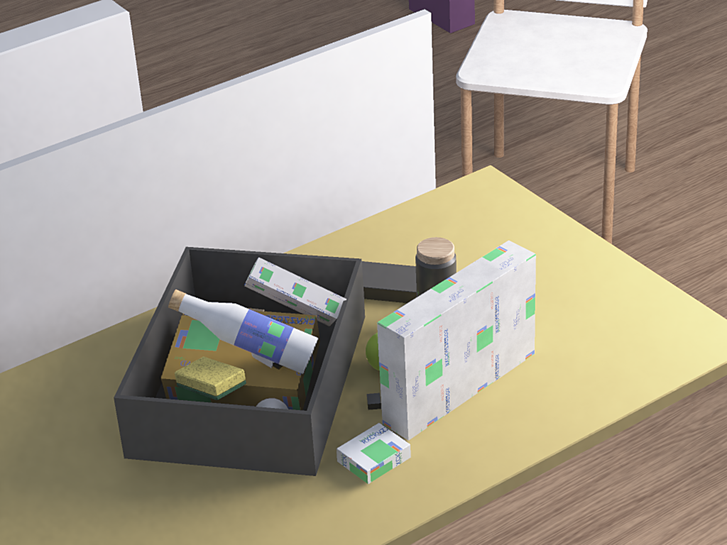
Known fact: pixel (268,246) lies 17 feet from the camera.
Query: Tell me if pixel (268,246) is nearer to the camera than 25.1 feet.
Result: yes
